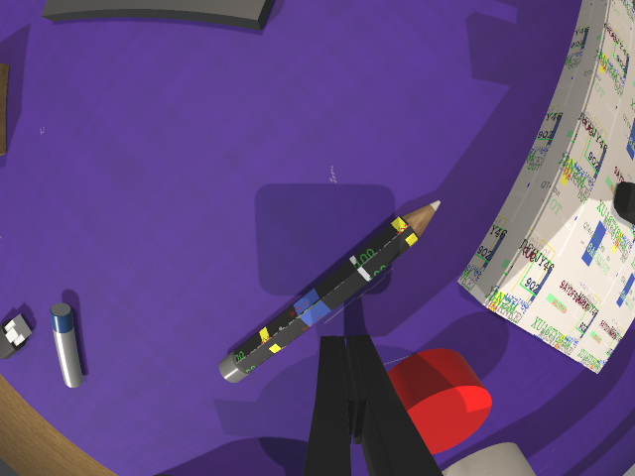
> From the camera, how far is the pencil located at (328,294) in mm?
88
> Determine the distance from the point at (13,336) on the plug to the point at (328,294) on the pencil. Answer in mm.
157
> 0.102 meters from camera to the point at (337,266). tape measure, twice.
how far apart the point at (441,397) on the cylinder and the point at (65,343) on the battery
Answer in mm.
159
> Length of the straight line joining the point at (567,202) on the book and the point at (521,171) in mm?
23
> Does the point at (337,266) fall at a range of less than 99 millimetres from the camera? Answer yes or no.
no
